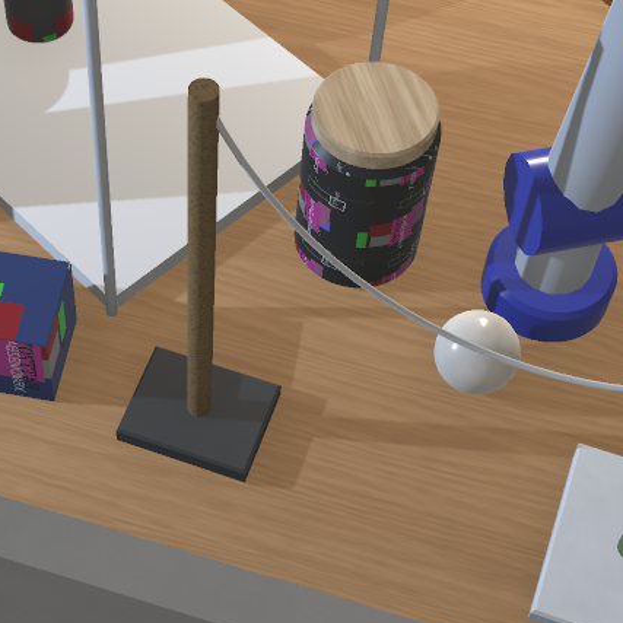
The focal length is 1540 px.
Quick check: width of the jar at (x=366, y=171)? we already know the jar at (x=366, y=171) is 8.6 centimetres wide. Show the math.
Physical size = 8.6 cm (given)
Answer: 8.6 cm
